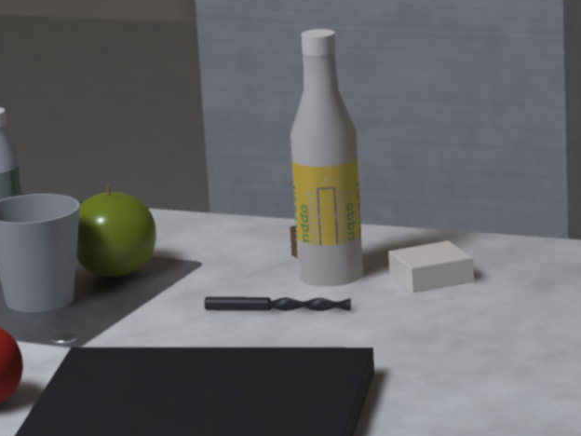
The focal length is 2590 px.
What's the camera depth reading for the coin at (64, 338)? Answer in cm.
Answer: About 227 cm.
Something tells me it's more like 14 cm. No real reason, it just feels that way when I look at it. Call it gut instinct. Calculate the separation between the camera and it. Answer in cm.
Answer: About 227 cm from the camera.
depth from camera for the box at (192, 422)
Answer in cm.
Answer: About 202 cm from the camera.
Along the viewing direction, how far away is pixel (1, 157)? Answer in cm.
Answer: 248 cm or so.
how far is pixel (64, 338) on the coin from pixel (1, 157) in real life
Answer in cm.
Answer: Around 28 cm, point to point.
